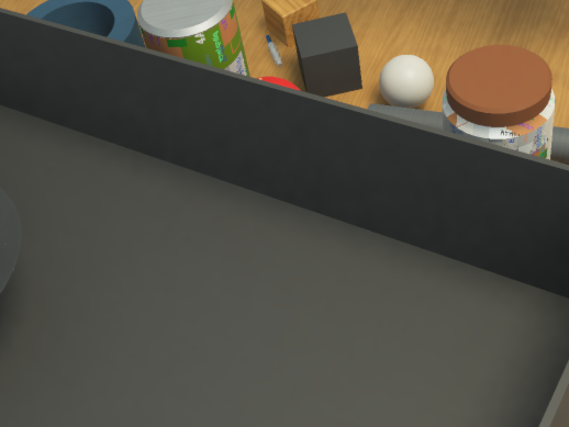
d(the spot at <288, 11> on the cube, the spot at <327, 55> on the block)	8 cm
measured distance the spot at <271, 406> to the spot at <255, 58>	34.8 cm
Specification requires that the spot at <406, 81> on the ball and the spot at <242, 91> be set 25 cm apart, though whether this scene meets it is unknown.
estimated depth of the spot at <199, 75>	65.6 cm
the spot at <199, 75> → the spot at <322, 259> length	15.5 cm
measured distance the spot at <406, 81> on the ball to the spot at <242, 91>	15.3 cm
